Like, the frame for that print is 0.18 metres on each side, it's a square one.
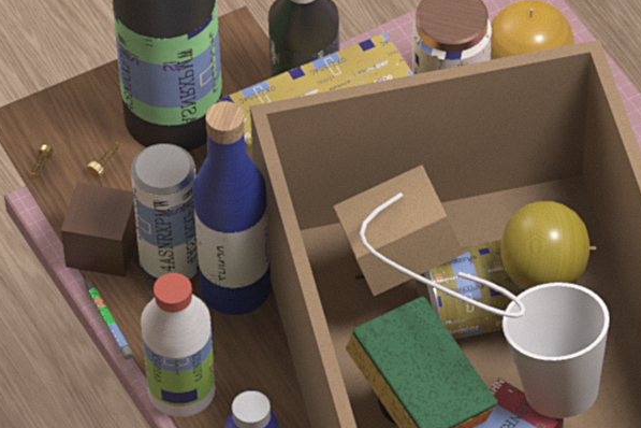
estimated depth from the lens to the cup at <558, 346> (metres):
2.87
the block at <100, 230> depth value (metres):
3.01
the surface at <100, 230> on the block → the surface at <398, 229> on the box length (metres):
0.27
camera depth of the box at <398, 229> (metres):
2.92
